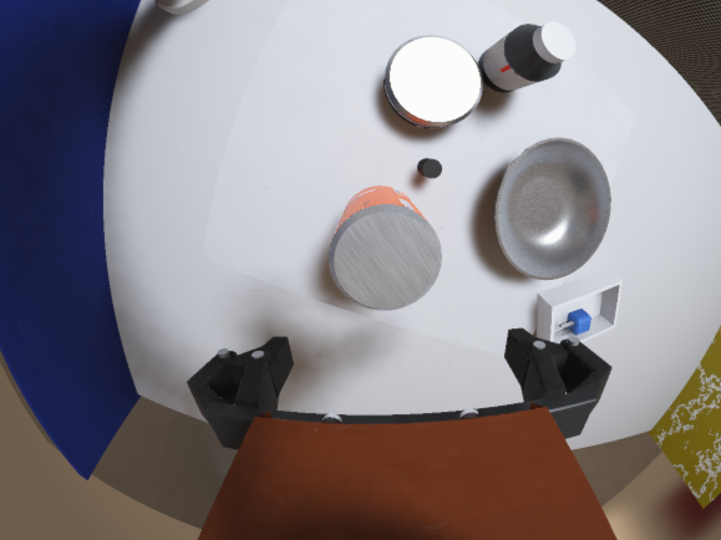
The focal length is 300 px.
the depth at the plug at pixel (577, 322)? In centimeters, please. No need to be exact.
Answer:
30 centimeters
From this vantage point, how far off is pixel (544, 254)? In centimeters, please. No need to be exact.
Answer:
28 centimeters
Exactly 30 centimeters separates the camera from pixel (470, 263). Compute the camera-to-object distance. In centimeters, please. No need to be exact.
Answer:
30 centimeters
